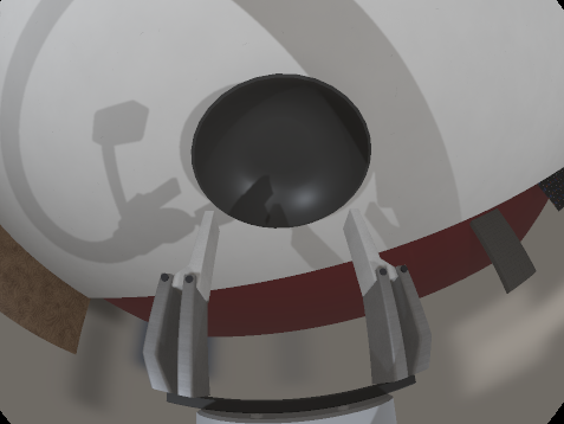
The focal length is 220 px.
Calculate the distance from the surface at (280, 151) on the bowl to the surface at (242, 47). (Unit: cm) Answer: 11.4 centimeters
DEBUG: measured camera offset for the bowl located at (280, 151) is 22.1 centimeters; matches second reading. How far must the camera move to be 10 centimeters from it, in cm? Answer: 12.1 centimeters
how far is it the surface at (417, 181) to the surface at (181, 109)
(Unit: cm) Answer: 31.4 centimeters
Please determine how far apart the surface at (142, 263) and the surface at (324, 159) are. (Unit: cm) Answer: 41.3 centimeters
